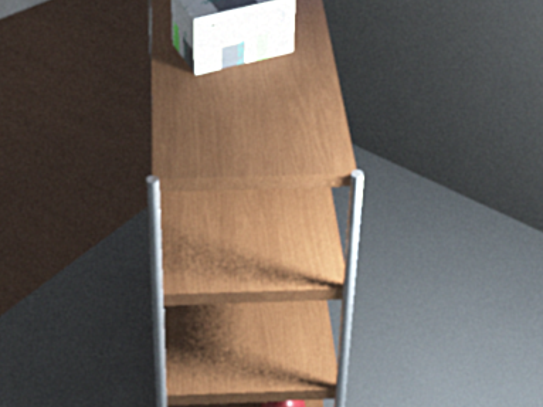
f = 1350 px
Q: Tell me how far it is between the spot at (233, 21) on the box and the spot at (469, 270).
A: 69 cm
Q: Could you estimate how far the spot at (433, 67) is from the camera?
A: 207 cm
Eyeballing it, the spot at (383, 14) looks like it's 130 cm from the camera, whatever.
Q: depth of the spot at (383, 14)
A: 207 cm
